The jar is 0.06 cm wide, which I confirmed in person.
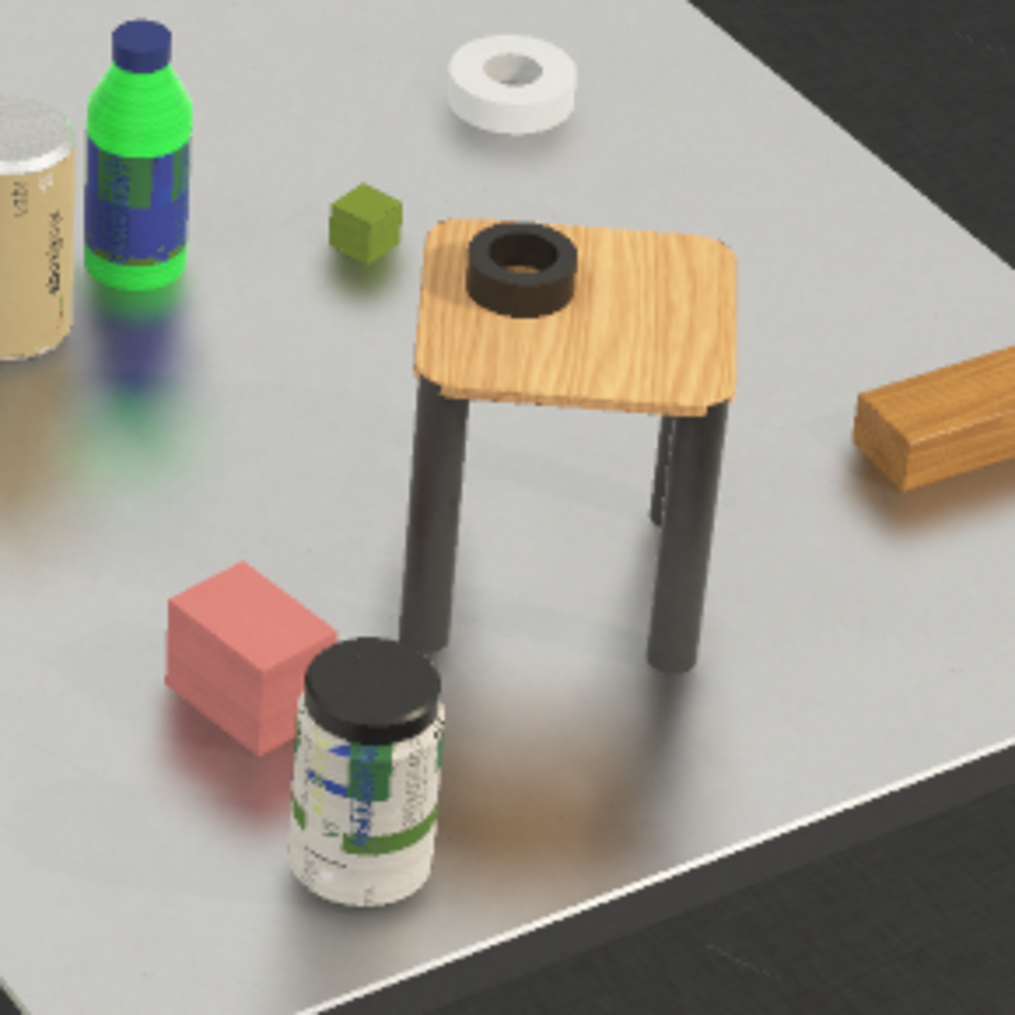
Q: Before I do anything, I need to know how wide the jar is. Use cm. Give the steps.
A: 0.06 cm can't be right, so I'll go by the picture.
Depth ≈ 214.5 cm
Endpoints: (297, 767), (440, 776)
Apparent span = √((440 - 297)² + (776 - 767)²) = 143 px
Focal length ≈ 4960 px
Real span = depth × apparent span / focal length = 214.5 × 143 / 4960 = 6.2 cm
